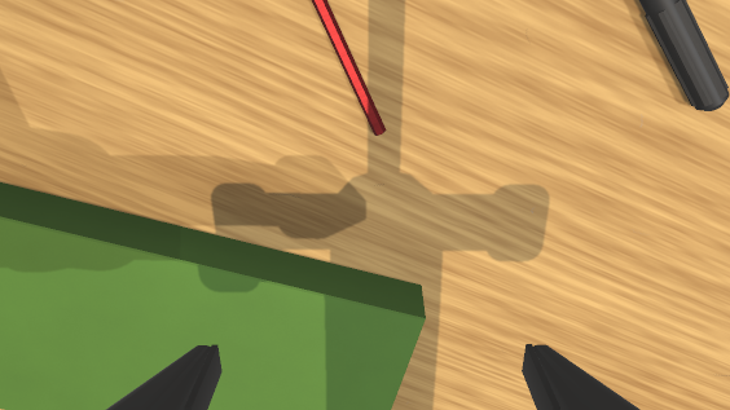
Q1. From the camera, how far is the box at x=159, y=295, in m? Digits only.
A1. 0.229

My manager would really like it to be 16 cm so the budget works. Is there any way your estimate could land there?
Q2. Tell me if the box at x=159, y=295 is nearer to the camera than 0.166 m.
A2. No

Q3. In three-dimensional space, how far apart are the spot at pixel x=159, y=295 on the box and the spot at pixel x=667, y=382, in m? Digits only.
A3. 0.273

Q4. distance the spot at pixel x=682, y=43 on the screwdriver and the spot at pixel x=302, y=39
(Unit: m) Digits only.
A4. 0.152

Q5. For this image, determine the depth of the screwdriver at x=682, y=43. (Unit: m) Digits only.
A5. 0.194

